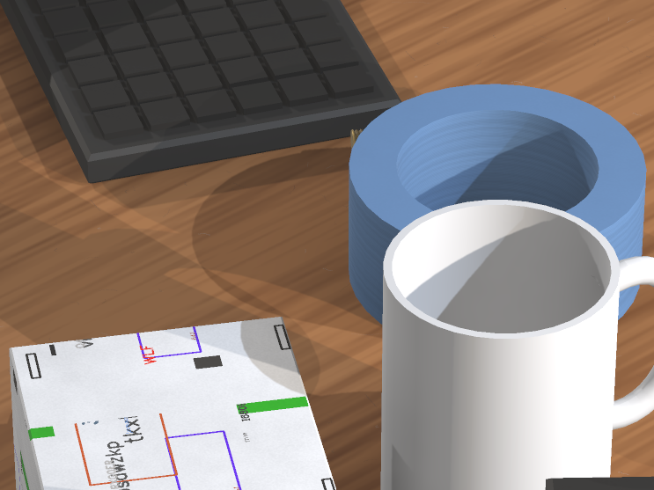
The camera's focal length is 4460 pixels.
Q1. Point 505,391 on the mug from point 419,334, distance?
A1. 0.03m.

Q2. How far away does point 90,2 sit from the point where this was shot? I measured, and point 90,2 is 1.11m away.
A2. 1.11m.

